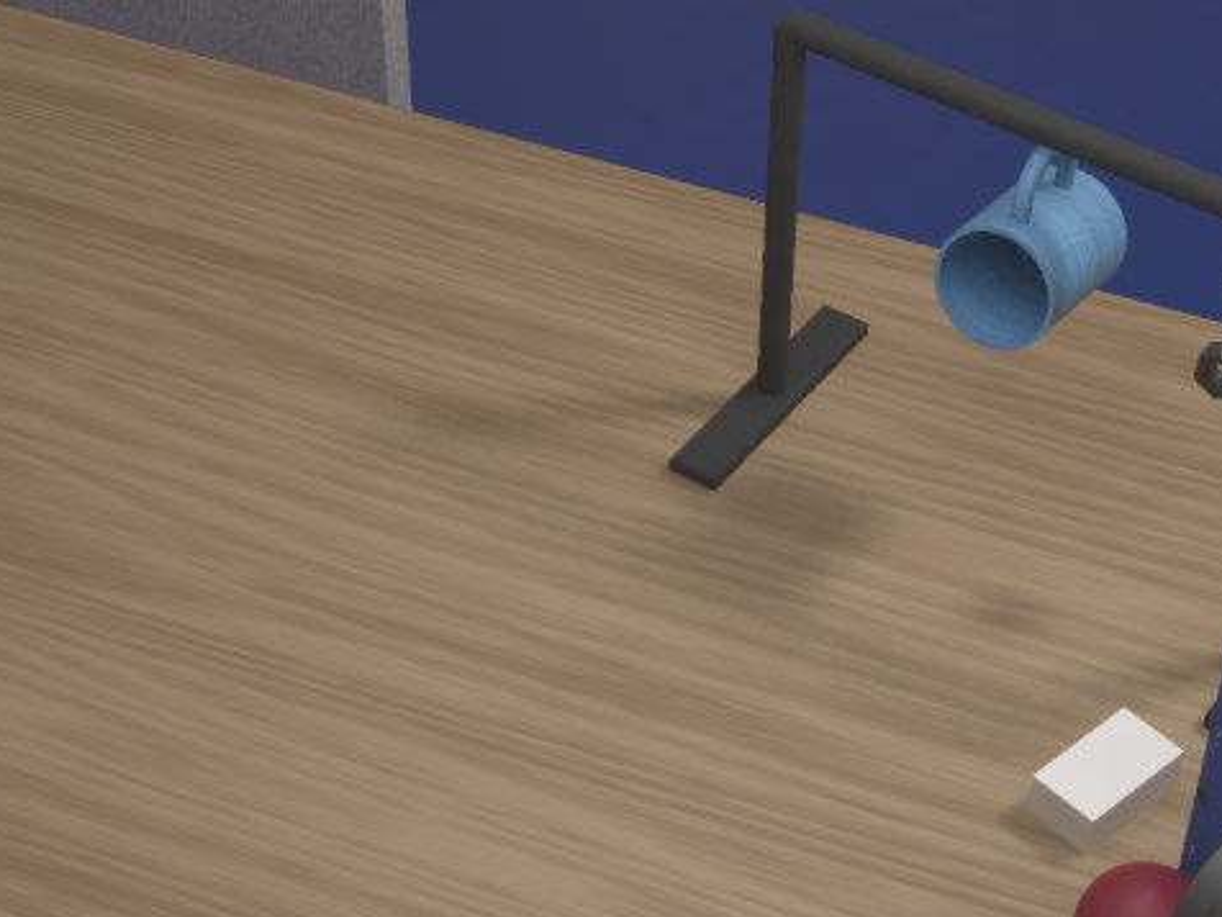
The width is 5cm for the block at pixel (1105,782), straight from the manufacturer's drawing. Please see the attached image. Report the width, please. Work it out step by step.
Actual size = 5.0 cm (your figure)
Answer: 5.0 cm
